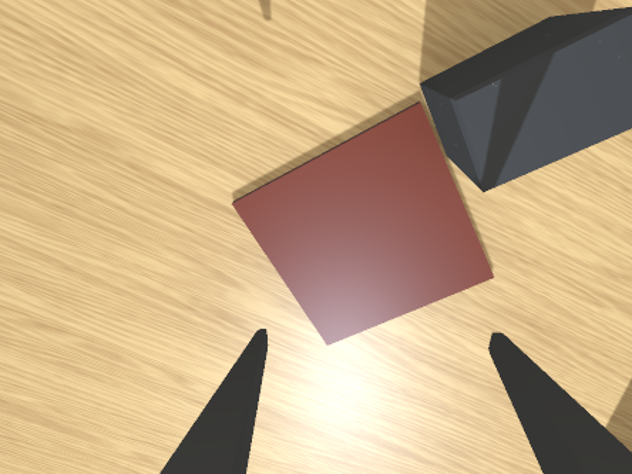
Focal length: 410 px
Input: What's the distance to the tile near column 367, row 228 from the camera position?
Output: Roughly 20.6 cm.
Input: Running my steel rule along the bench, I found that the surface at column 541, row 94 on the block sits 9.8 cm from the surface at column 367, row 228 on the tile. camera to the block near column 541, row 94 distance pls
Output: 12.9 cm from the camera.
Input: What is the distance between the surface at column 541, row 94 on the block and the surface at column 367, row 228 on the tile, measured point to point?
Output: According to the information above, 9.8 cm.
